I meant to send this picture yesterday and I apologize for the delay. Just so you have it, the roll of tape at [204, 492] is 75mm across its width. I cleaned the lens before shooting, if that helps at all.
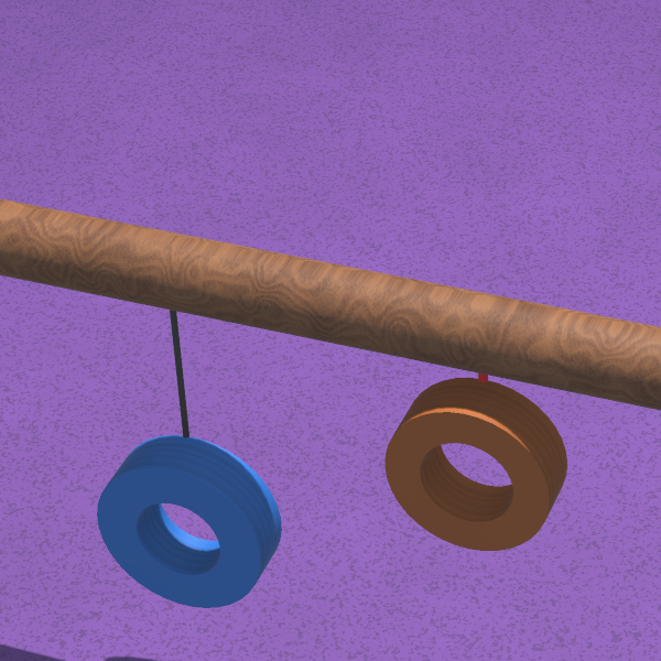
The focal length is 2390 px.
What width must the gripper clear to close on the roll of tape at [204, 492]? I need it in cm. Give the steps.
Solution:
True size = 7.5 cm (as stated)
There's nothing to calculate: the width is 7.5 cm.
